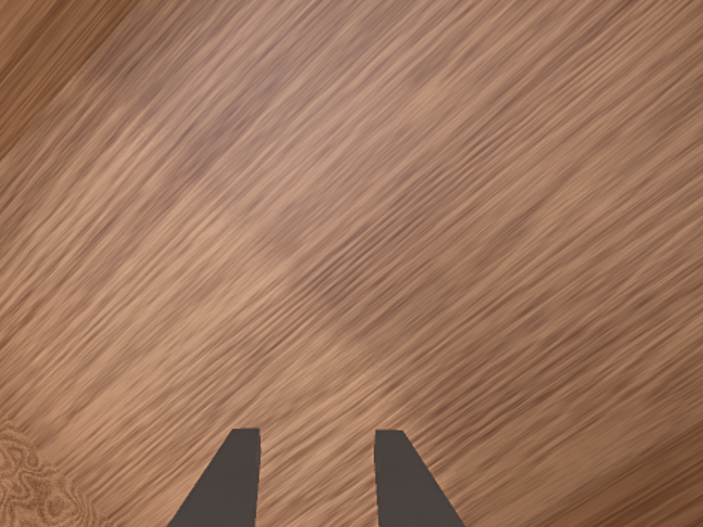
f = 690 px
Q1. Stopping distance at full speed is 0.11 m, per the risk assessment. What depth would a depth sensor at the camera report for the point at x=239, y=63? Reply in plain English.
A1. Estimated at 0.242 m.

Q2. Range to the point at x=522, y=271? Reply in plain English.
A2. Estimated at 0.248 m.

